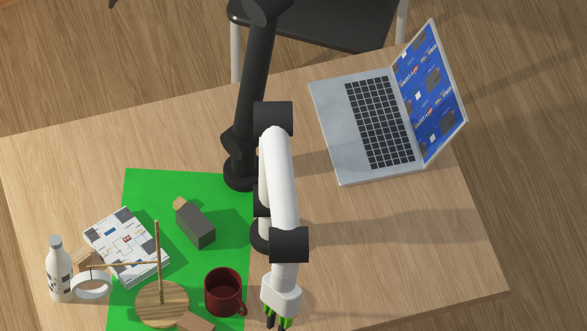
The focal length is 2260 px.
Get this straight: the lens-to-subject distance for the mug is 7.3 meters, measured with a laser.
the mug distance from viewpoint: 7.3 meters
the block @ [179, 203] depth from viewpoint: 7.46 meters
